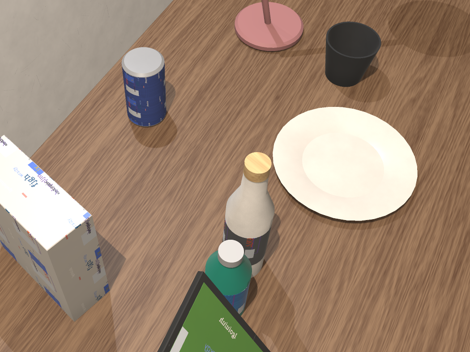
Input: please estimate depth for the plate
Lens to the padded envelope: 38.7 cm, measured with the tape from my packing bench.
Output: Approx. 94.5 cm
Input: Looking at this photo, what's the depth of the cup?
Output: Approx. 105.8 cm
